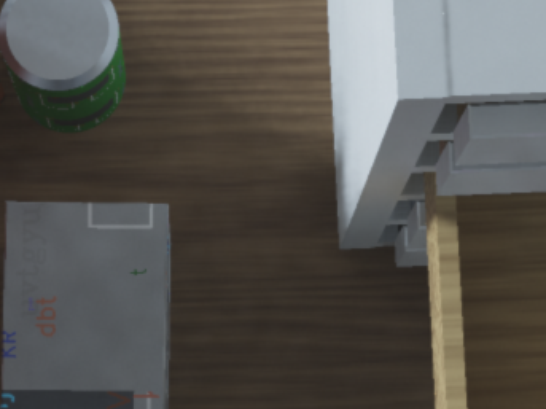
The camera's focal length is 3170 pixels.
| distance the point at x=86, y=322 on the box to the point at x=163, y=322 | 0.03 meters |
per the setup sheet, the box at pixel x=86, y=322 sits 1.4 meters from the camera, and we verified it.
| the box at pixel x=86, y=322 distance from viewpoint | 1.4 meters |
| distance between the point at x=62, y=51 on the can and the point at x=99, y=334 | 0.13 meters |
